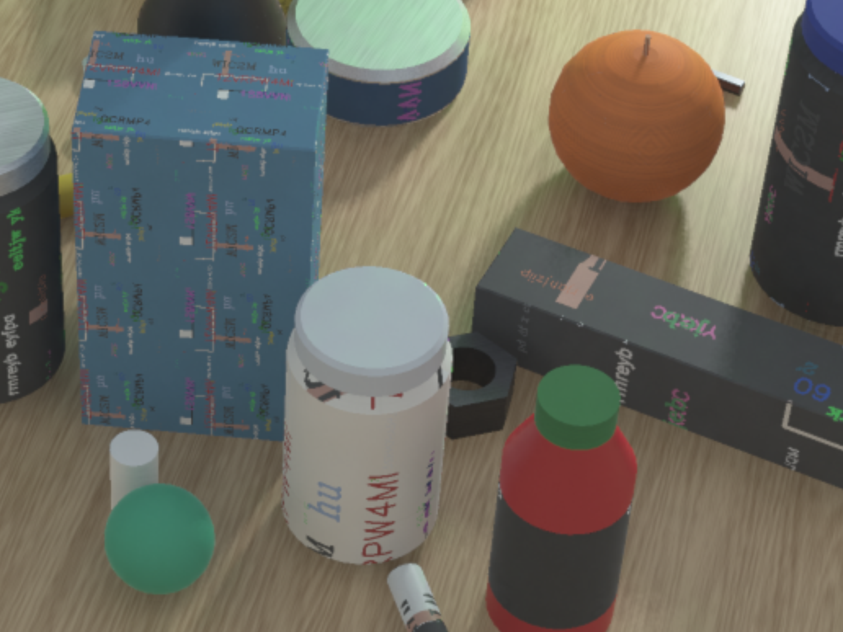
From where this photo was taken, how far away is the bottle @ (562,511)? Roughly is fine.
roughly 103 cm

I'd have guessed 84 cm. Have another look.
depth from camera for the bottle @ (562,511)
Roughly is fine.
roughly 103 cm

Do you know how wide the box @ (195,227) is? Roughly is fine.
roughly 9 cm

